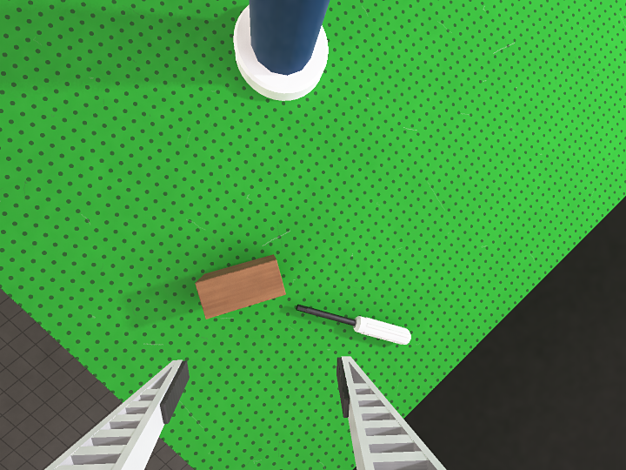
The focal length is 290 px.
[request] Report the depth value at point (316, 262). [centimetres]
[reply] Close to 30.5 centimeters.
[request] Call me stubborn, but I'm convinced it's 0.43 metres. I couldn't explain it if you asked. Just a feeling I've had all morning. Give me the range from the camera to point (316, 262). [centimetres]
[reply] Roughly 30.5 centimeters.
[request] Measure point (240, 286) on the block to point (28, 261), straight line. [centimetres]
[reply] Straight line: 19.2 centimeters.
